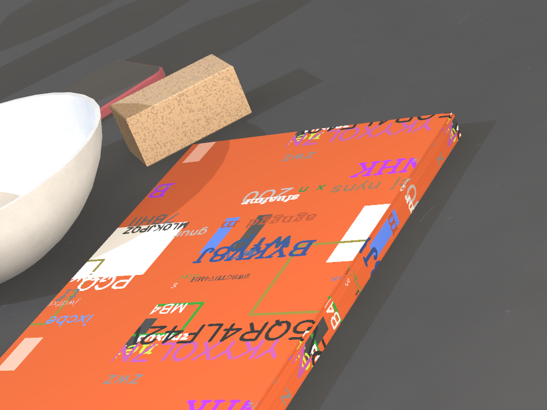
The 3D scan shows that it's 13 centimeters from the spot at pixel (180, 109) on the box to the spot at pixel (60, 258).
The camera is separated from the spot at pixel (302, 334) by 62.7 centimeters.
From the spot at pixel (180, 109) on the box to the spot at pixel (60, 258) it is 13 centimeters.
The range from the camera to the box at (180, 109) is 89.2 centimeters.
